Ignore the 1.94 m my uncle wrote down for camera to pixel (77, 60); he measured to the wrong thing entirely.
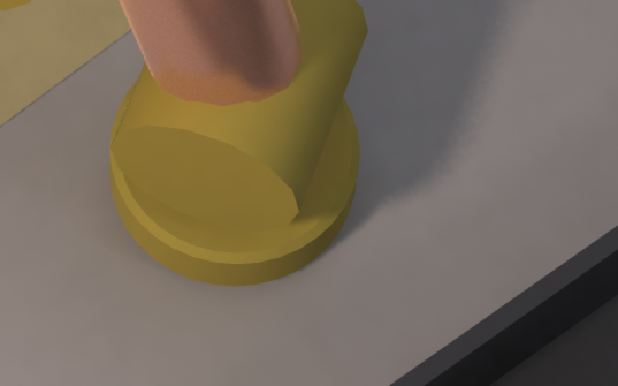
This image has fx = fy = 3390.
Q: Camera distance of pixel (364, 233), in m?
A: It's about 1.68 m away.
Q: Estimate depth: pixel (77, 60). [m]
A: Roughly 2.57 m.
